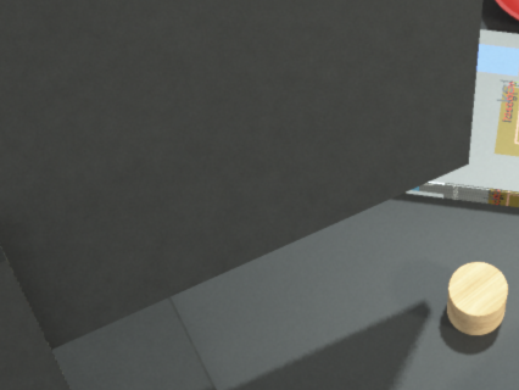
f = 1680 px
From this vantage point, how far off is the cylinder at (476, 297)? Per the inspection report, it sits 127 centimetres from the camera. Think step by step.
Depth ≈ 127.0 cm (your figure)
No estimate is needed, so the answer is 127.0 cm.
